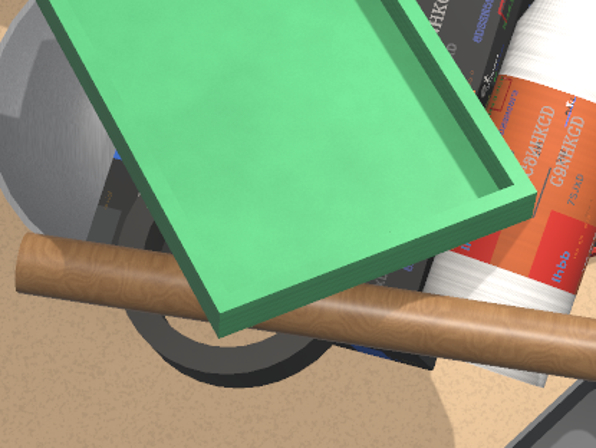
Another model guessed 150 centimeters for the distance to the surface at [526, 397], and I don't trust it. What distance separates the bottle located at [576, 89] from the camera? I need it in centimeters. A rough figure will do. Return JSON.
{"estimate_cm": 107}
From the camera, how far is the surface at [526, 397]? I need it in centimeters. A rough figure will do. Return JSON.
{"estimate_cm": 123}
